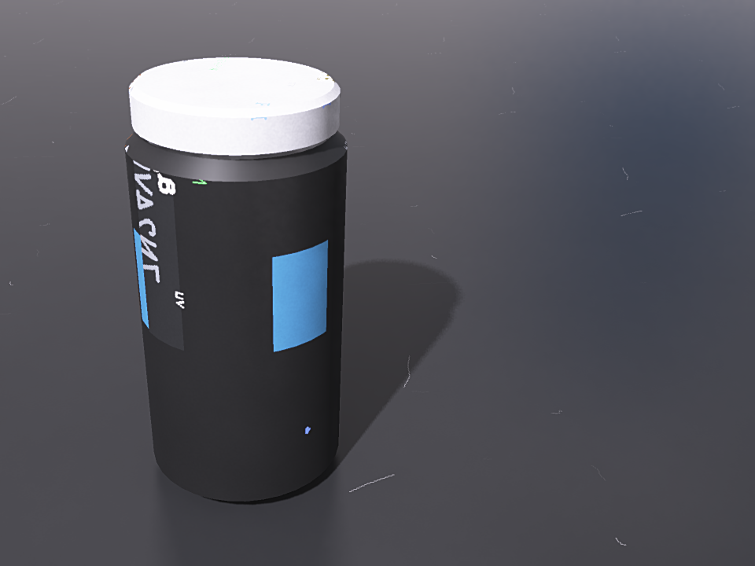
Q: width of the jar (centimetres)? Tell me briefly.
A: Close to 6.7 centimetres.
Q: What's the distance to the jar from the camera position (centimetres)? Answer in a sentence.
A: The jar sits about 25.9 centimetres away.
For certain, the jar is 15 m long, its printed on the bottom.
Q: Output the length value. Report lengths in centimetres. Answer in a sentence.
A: About 15.3 centimetres, going by the photo. Is 15 m a typo?
